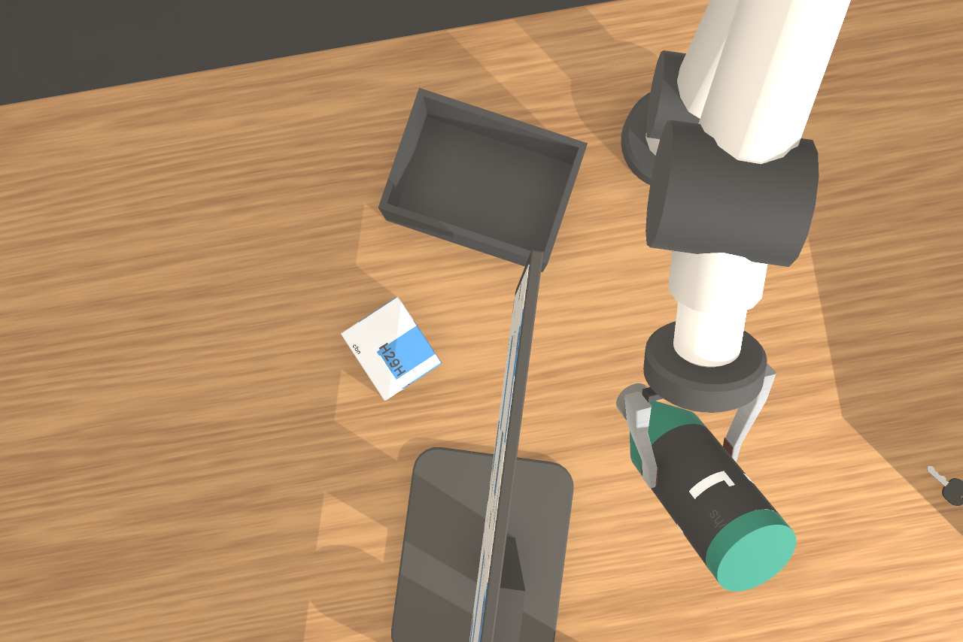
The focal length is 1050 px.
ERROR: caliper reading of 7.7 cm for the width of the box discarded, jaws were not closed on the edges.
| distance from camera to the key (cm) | 110.8 |
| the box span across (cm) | 7 |
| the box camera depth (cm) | 109.3 |
